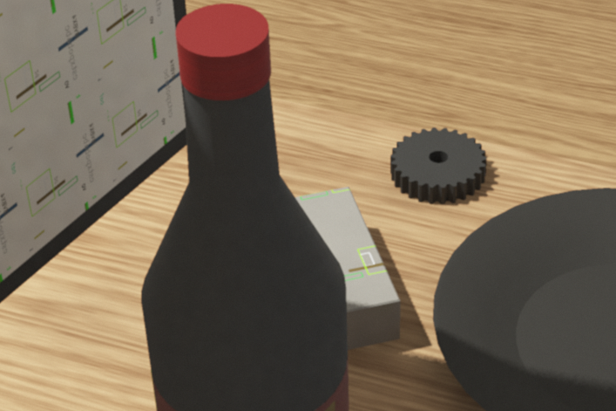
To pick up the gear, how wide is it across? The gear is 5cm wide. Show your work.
Real size ≈ 5.0 cm (as stated)
Answer: 5.0 cm
